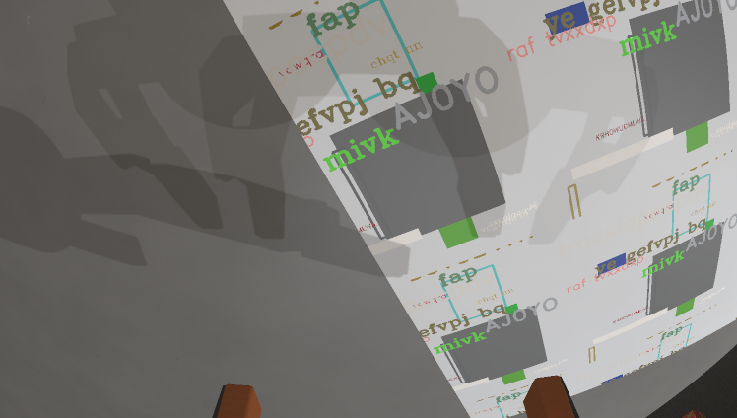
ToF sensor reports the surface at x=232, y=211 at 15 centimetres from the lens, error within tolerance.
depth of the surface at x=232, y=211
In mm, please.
150mm.
